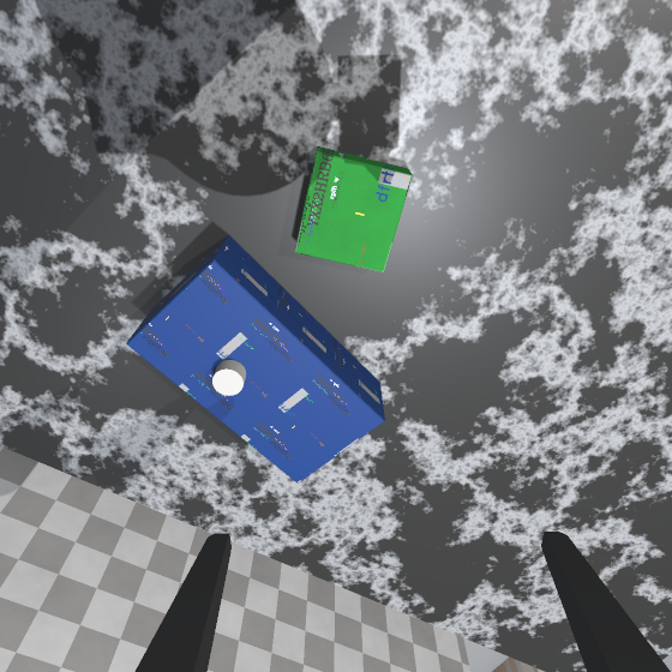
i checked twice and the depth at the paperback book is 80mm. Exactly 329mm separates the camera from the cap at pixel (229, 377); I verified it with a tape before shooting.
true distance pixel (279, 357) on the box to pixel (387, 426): 126mm
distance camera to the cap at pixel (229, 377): 329mm
